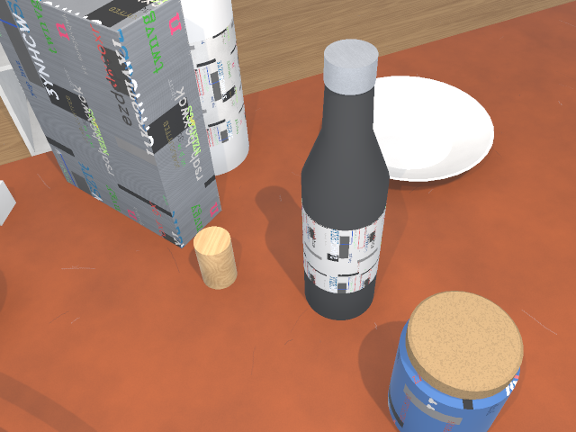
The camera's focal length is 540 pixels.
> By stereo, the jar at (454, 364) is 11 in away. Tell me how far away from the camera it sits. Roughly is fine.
11 in
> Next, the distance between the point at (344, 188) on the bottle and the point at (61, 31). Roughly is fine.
About 8 in
